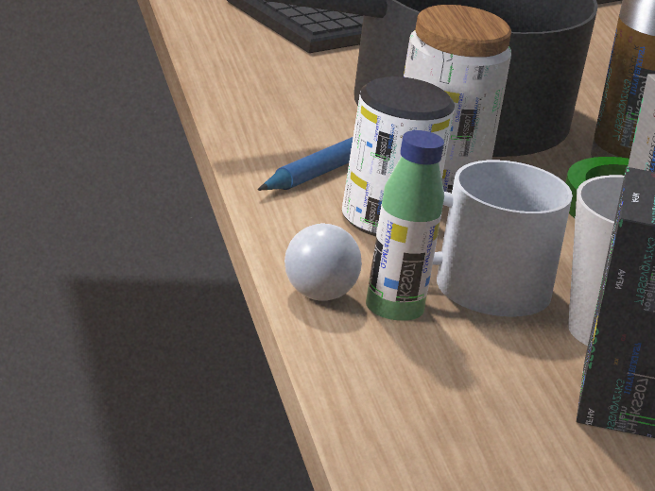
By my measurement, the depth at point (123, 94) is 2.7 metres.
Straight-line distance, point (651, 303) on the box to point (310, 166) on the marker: 0.31 metres.
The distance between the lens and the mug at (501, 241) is 1.33 metres.
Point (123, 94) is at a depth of 2.7 metres.
